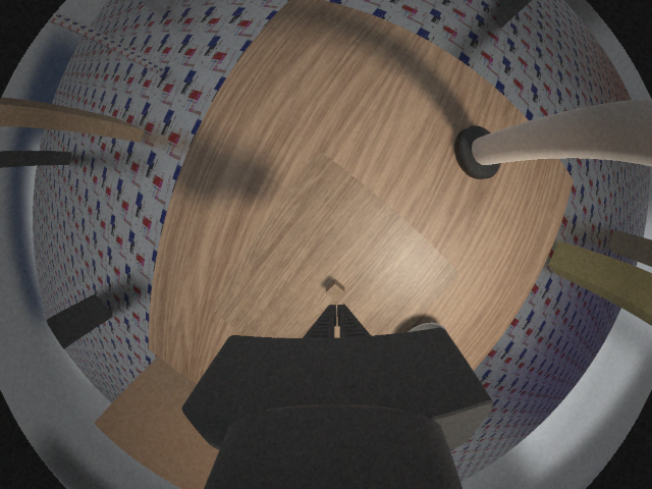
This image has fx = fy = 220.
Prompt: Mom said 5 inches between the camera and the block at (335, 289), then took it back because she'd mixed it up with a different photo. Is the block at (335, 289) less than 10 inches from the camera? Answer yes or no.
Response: no

